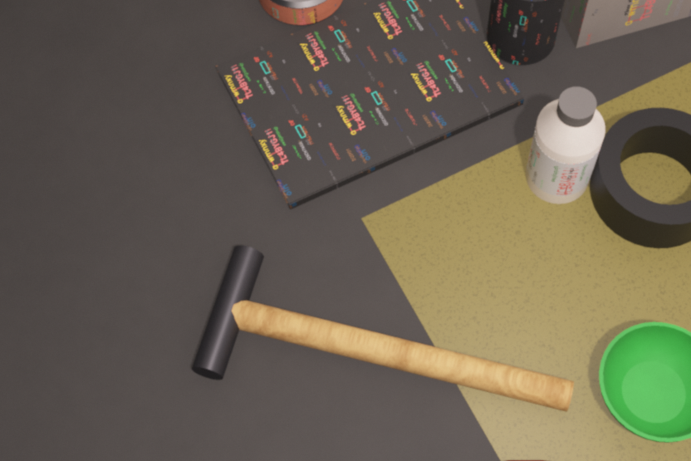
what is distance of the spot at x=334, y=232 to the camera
around 0.983m
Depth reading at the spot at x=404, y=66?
around 1.041m
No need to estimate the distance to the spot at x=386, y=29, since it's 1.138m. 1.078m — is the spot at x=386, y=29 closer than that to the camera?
nope
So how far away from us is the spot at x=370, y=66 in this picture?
around 1.12m
